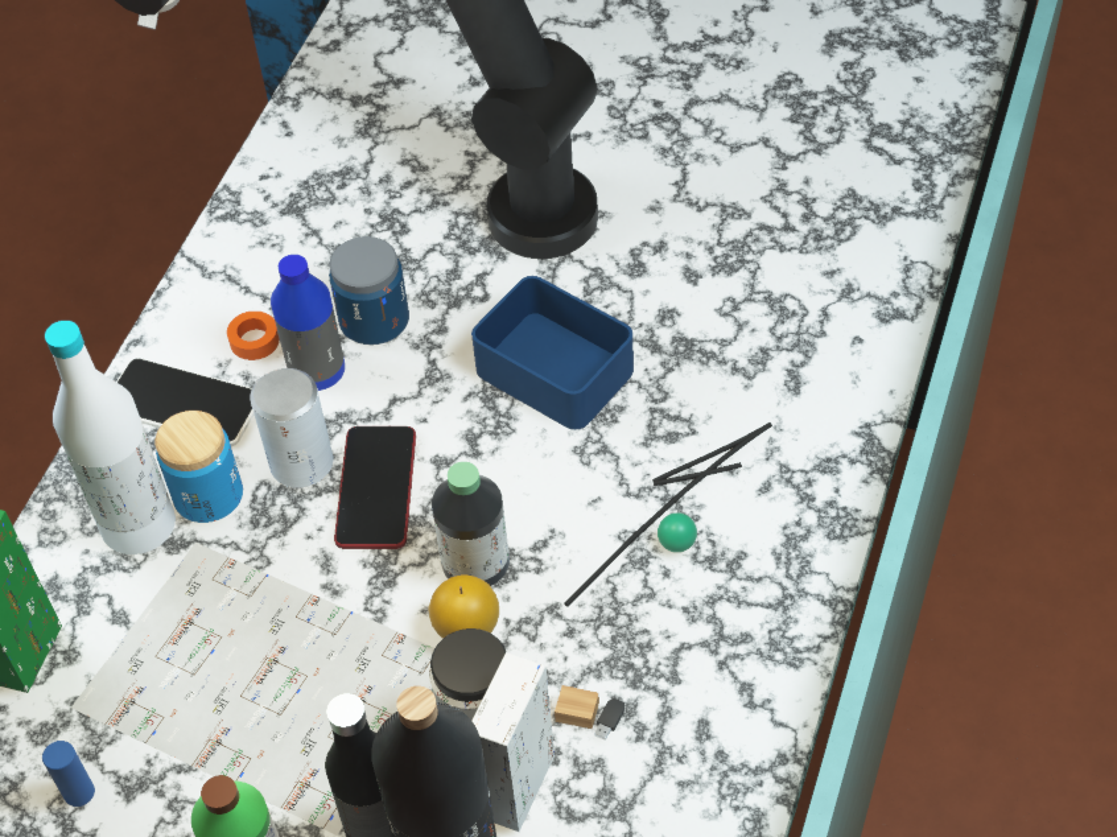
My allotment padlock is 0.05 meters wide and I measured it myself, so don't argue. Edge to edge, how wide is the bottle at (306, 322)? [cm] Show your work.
Distance from the camera ≈ 195.5 cm
Opposite edges: (278, 329), (334, 315)
Size in pixels = √((334 − 278)² + (329 − 315)²) = 58 px
Focal length ≈ 1910 px
Physical size = distance from the camera × size in pixels / focal length = 195.5 × 58 / 1910 = 5.9 cm
